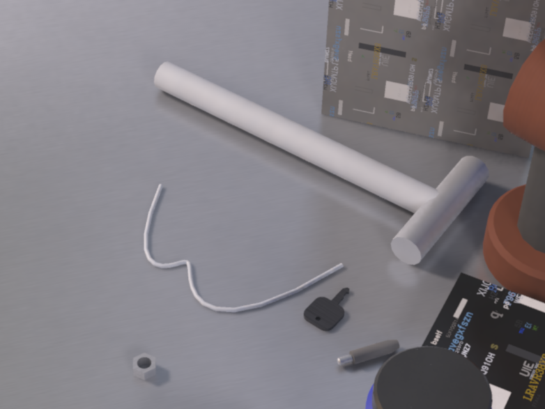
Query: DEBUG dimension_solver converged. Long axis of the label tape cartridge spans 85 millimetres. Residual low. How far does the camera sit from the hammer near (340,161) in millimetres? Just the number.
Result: 1105
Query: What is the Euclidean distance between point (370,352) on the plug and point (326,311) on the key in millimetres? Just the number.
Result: 52
